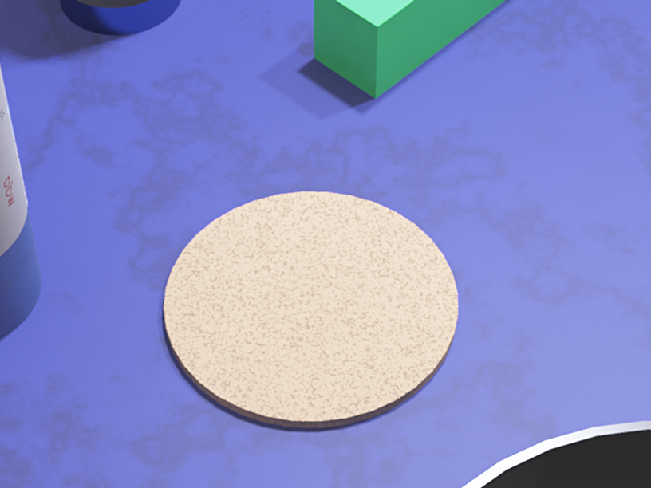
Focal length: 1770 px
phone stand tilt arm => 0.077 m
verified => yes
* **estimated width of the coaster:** 0.104 m
